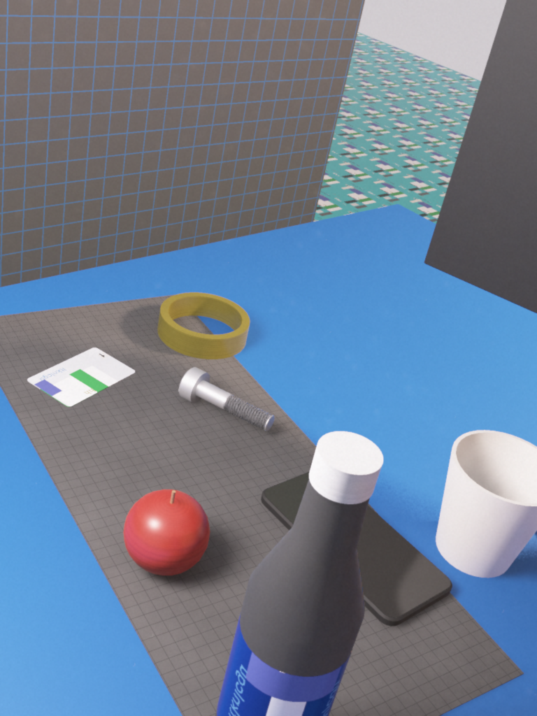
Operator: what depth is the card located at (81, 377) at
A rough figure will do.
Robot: 79 cm
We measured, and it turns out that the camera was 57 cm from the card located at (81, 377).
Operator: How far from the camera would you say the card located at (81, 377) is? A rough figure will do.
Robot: 57 cm
